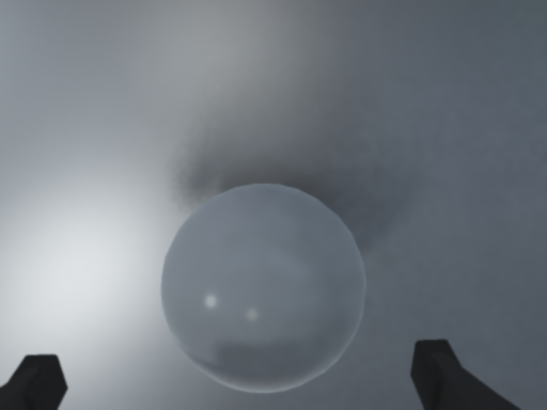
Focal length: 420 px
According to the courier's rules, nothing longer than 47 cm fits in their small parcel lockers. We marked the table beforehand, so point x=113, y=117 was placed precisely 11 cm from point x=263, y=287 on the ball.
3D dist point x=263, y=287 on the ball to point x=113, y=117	11 cm
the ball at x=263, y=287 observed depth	13 cm
